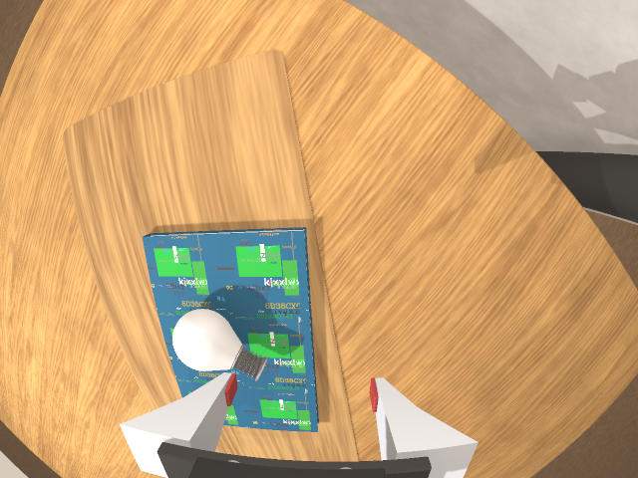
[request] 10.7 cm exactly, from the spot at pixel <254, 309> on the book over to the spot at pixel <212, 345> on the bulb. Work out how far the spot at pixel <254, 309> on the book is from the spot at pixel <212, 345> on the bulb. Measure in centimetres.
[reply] 10.7 cm
